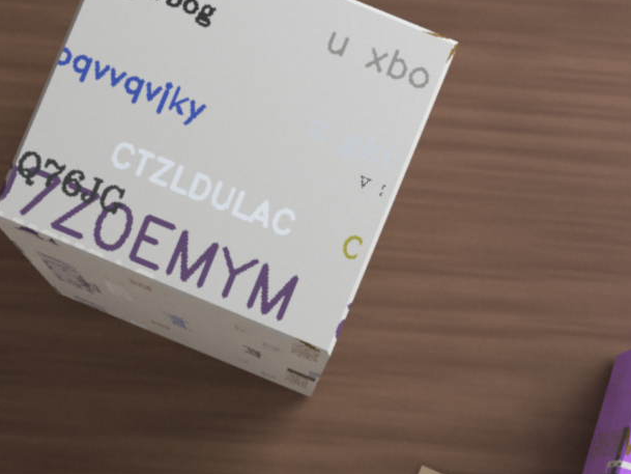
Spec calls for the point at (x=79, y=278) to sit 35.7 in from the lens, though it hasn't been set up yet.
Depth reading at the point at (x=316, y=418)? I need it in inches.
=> approx. 31.4 in
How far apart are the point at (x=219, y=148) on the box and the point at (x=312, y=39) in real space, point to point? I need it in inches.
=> approx. 1.1 in
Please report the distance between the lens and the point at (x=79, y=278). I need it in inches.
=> approx. 26.9 in
